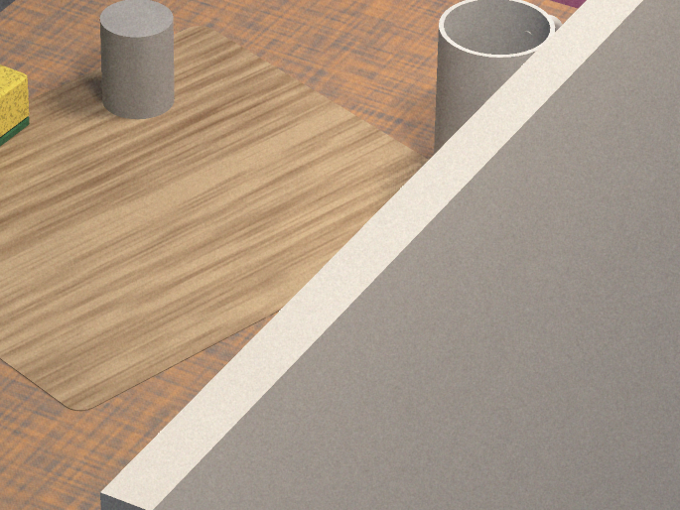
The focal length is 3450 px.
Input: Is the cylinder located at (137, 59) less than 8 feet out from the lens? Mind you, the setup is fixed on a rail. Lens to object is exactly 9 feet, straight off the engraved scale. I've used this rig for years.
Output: no
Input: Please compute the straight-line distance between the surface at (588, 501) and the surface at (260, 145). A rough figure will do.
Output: roughly 3 feet
